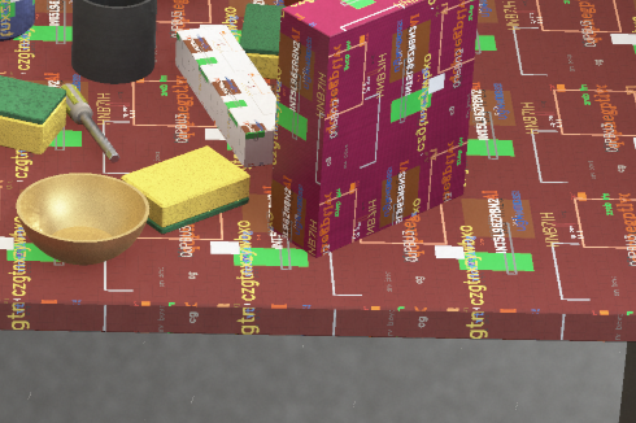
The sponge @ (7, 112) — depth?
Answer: 12.4 feet
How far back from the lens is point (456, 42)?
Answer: 12.1 feet
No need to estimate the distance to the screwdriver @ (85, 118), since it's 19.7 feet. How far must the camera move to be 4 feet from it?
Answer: 15.7 feet
